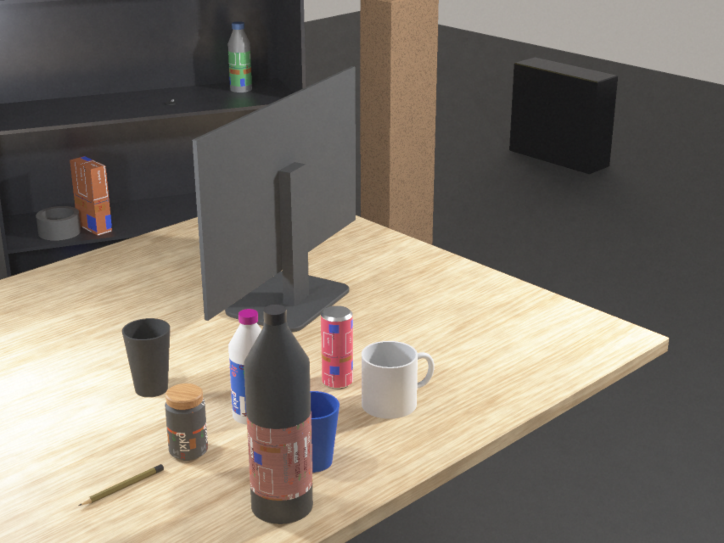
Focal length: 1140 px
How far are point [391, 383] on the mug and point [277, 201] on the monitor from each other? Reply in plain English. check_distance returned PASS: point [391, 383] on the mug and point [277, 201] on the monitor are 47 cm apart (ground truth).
The 3D distance between point [391, 383] on the mug and point [277, 201] on the monitor comes to 47 cm.
